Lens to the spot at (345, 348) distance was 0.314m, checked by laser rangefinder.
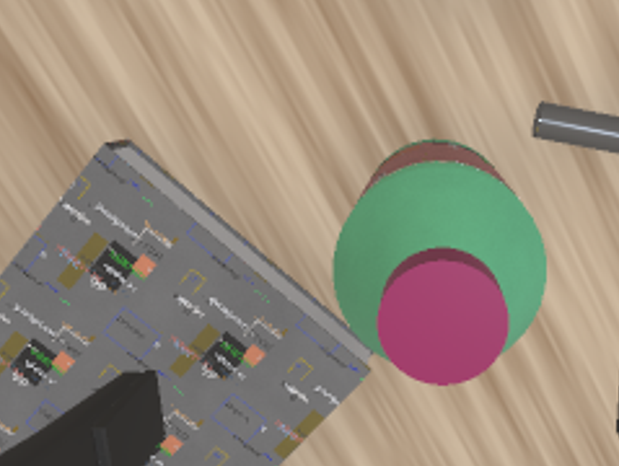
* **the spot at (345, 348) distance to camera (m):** 0.314
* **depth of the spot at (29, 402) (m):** 0.344
